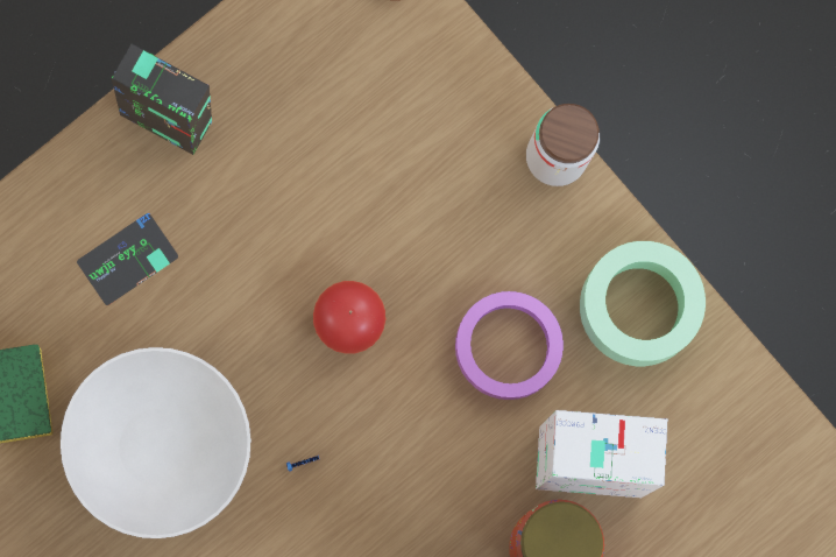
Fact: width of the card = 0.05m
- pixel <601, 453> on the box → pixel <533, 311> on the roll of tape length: 0.2m
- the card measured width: 0.05m
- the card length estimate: 0.08m
